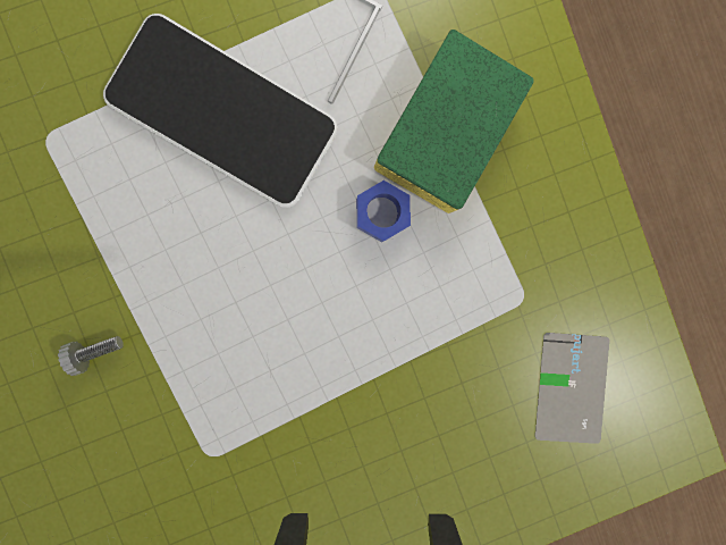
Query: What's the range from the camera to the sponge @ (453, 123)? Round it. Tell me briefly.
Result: Around 0.33 m.
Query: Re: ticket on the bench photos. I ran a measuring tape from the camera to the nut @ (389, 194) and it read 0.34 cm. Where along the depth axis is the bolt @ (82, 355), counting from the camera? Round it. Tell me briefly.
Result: It's about 0.33 m away.
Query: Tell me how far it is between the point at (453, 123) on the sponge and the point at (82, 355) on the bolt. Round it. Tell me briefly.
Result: approx 0.31 m
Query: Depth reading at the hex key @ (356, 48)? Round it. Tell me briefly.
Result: It's roughly 0.35 m from the lens.
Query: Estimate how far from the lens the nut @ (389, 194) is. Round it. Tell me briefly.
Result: It looks closer to 0.34 m, so I'd double-check that 0.34 cm.
